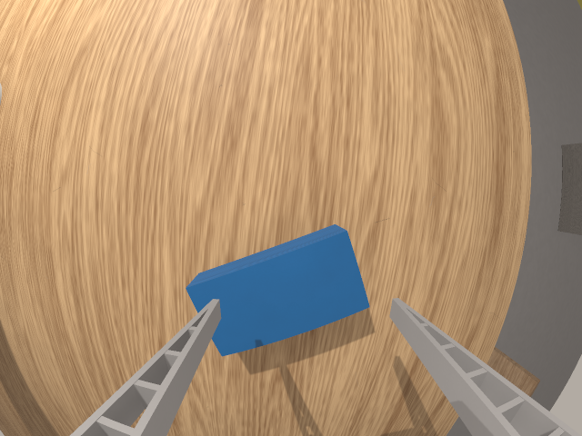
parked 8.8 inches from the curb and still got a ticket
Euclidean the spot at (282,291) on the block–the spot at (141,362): 6.7 inches.
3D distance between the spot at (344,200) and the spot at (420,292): 4.3 inches.
